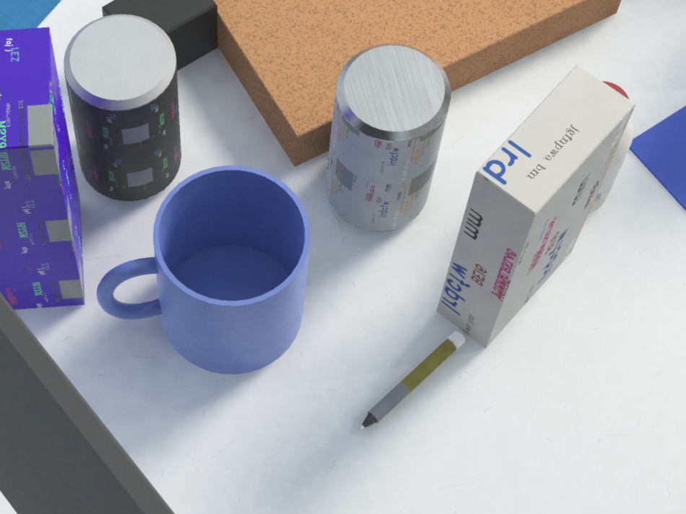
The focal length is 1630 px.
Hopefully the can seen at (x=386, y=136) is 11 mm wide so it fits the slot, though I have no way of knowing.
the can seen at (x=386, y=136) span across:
64 mm
